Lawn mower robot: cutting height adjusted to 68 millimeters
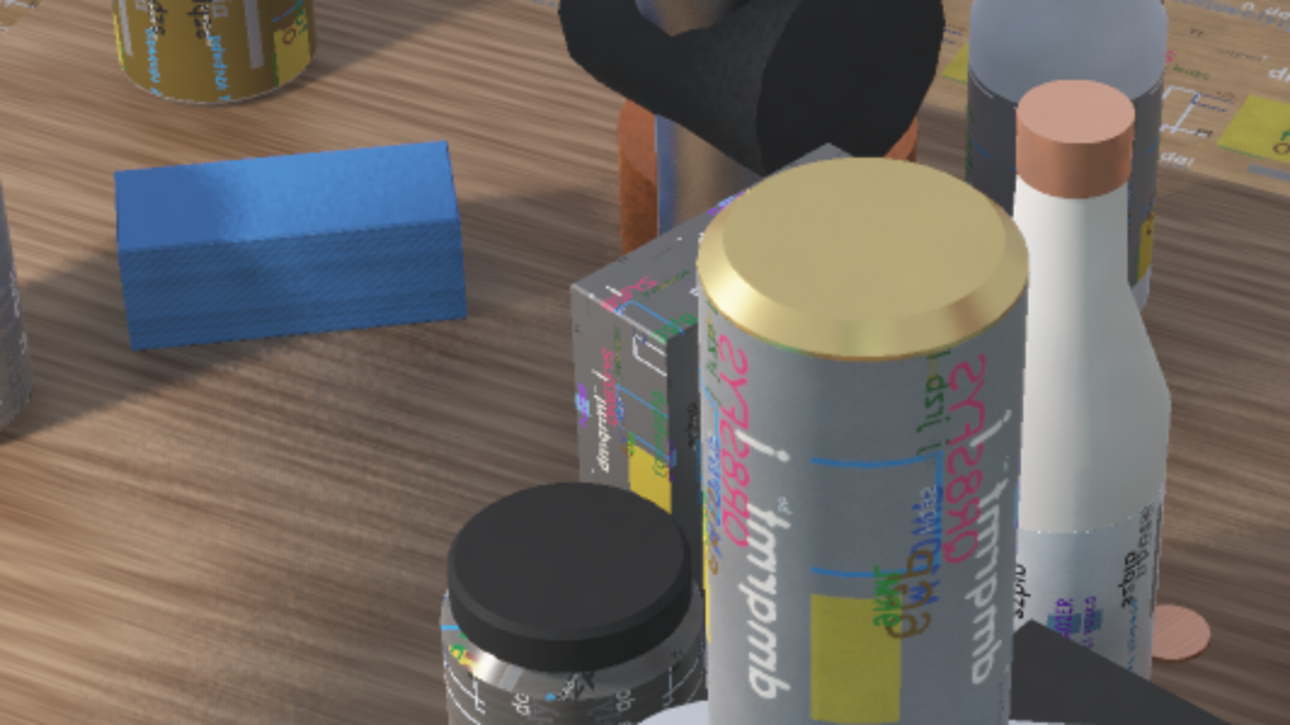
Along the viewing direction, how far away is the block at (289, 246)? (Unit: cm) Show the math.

Real size ≈ 11.3 cm
Edges: (120, 261), (458, 229)
Size in the image = √((458 - 120)² + (261 - 229)²) = 340 px
Focal length ≈ 3740 px
Distance from the camera = focal length × real size / size in the image = 3740 × 11.3 / 340 = 124.3 cm
